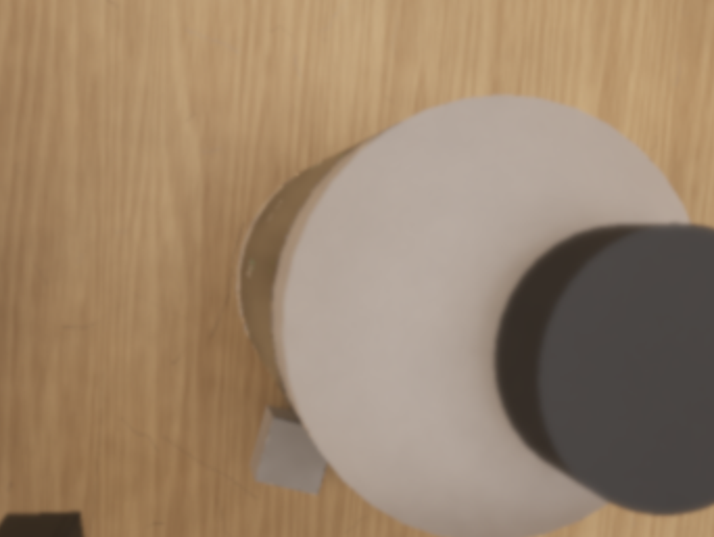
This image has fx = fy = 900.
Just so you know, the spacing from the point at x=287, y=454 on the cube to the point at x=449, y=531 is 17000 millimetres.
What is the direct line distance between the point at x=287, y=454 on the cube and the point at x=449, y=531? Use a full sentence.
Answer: I think there's been a mix-up: it looks like 98 millimetres, not 17000 millimetres.
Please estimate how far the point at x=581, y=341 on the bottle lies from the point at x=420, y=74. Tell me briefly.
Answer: About 171 millimetres.
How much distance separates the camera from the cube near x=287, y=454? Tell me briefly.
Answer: It's roughly 228 millimetres from the lens.
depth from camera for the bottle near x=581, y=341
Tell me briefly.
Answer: The camera is 88 millimetres from the bottle near x=581, y=341.
